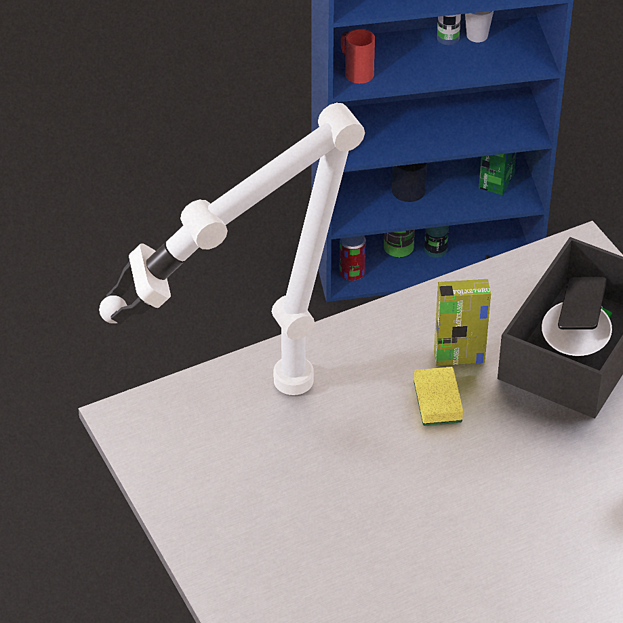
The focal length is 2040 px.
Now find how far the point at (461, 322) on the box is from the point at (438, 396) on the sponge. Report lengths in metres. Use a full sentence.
The vector from the point at (438, 396) on the sponge to the point at (461, 322) on the box has a length of 0.14 meters.

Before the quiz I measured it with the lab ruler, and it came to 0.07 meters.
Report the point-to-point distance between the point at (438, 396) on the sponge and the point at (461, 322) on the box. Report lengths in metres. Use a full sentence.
A straight line from the point at (438, 396) on the sponge to the point at (461, 322) on the box would be 0.07 meters long.

